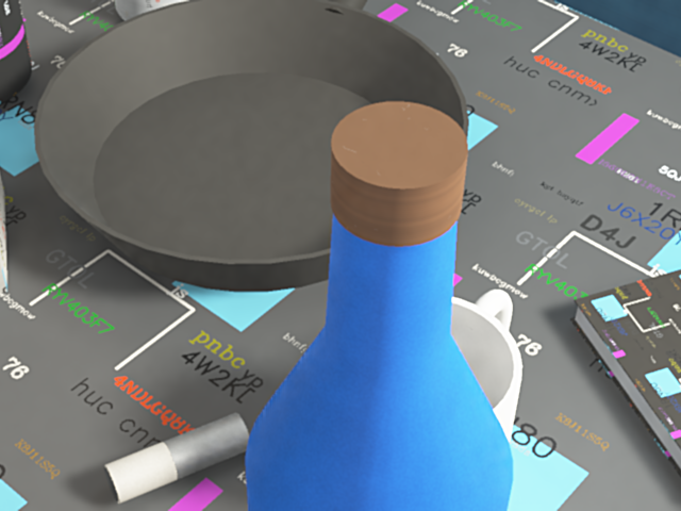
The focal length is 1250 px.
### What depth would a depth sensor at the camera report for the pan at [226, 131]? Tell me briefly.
74.6 cm or so.

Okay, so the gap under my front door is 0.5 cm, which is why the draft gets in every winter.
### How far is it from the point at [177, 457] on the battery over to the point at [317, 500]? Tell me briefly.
About 24.7 cm, straight-line.

